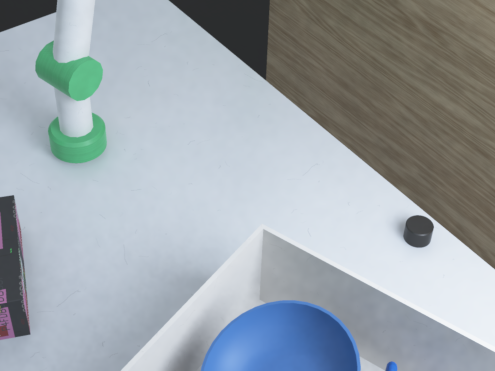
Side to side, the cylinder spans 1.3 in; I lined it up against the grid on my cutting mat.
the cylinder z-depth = 43.2 in
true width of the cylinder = 1.3 in
